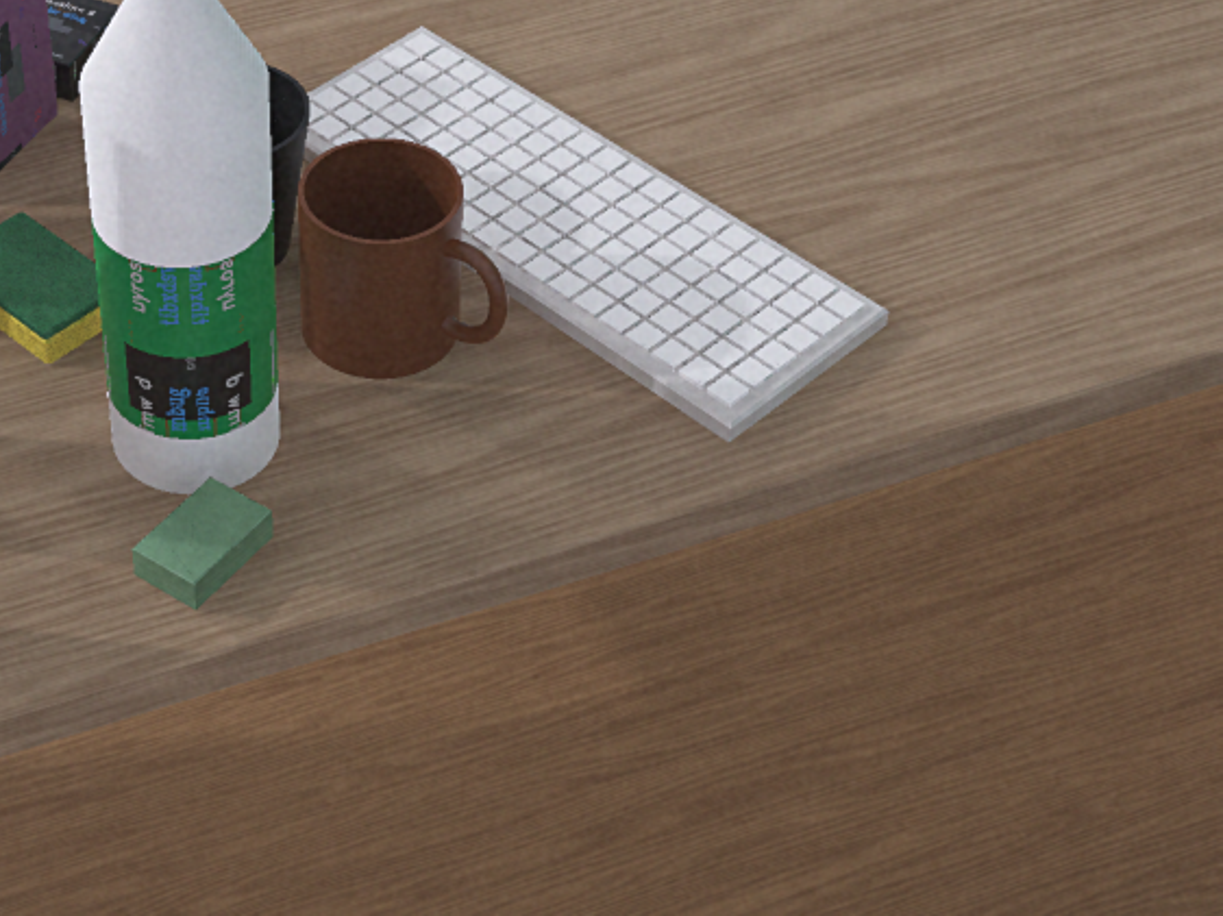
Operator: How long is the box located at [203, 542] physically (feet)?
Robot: 0.2
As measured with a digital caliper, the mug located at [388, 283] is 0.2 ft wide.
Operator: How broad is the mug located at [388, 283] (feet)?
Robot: 0.2
